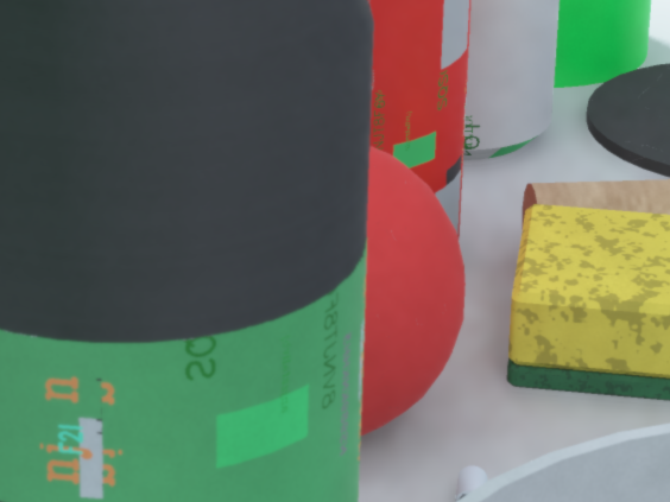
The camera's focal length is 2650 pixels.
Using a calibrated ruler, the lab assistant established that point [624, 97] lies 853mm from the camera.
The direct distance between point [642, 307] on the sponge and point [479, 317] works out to 62mm.
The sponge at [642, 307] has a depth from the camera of 671mm.
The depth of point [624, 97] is 853mm.
